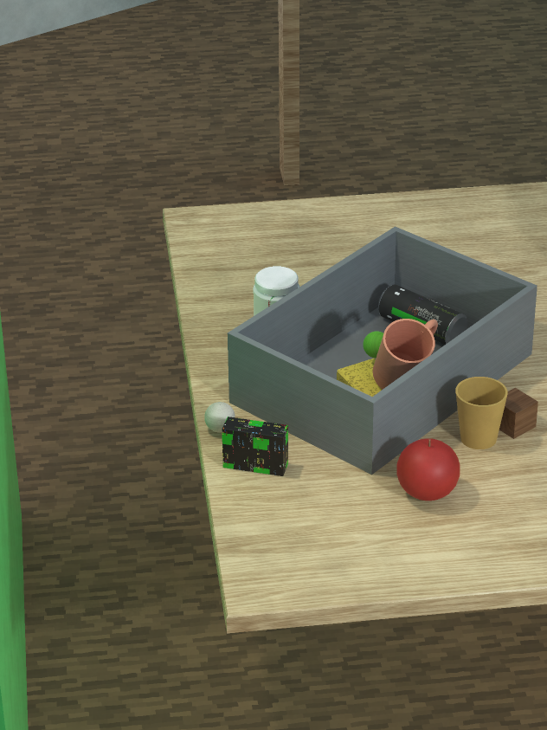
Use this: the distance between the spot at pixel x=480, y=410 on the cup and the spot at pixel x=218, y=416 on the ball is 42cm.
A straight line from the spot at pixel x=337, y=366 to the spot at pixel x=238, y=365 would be 22cm long.
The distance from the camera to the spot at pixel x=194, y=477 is 427cm.
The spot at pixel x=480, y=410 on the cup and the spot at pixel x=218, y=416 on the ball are 42cm apart.
